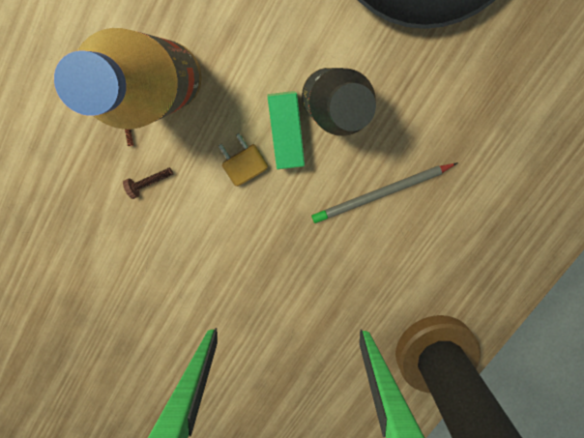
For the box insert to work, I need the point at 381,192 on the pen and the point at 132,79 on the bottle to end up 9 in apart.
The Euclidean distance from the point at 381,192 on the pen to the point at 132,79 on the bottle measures 10.2 in.
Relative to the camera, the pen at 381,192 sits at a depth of 16.9 in.
